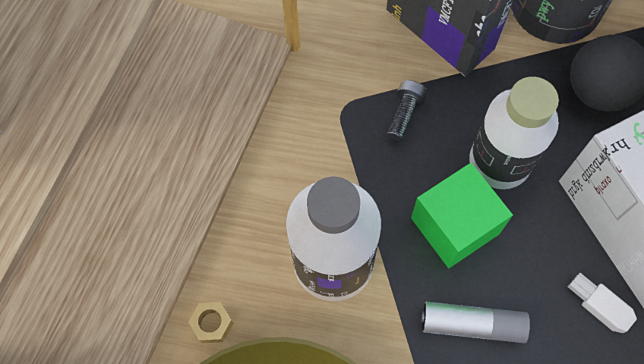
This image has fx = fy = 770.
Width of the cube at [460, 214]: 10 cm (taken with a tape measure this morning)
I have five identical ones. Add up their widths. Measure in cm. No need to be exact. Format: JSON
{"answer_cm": 50}
